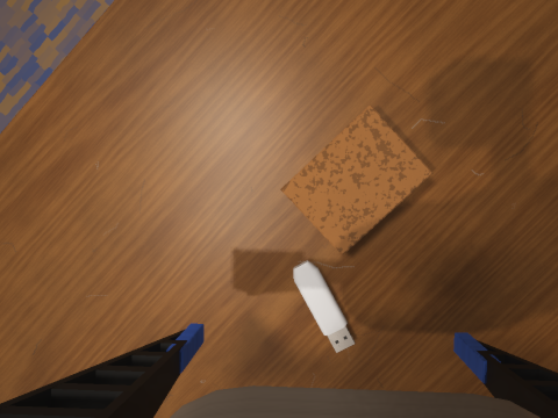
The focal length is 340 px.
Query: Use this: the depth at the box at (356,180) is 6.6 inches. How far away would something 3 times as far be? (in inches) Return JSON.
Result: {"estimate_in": 19.8}
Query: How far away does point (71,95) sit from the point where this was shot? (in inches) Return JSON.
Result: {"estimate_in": 8}
